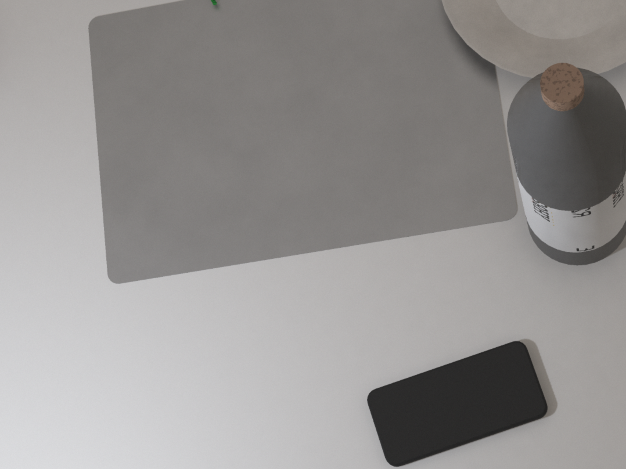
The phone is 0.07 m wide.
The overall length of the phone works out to 0.15 m.
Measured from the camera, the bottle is 1.26 m away.
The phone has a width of 0.07 m.
